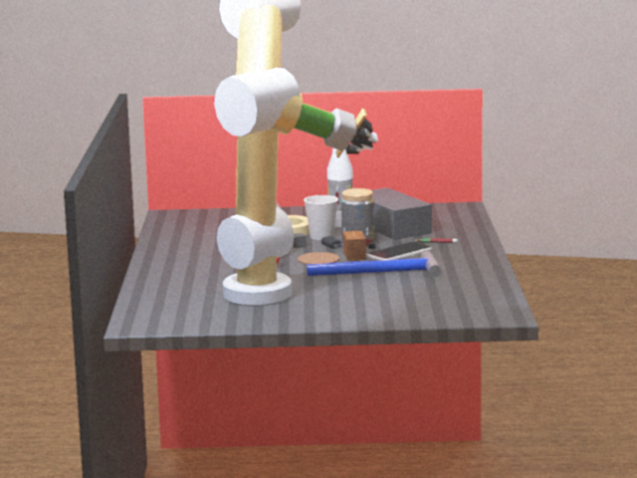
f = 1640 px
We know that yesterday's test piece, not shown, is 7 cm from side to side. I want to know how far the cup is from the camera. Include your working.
True span: about 6.5 cm
Opposite edges: (307, 217), (334, 217)
Apparent span = 334 - 307 = 27 px
Distance = focal length * true span / apparent span = 1640 * 6.5 / 27 = 394.8 cm
